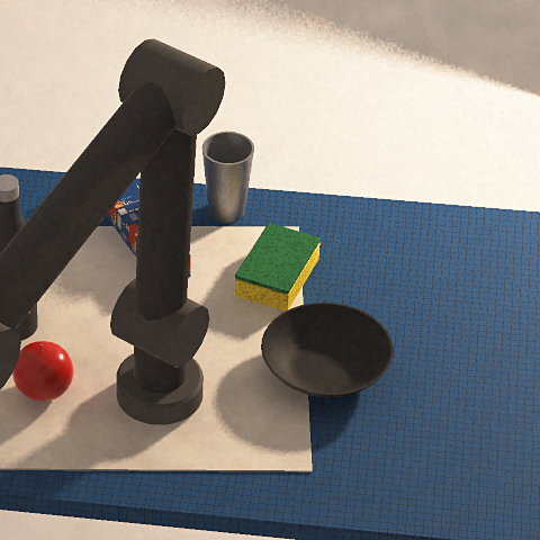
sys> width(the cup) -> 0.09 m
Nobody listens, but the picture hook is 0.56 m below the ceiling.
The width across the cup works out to 0.09 m.
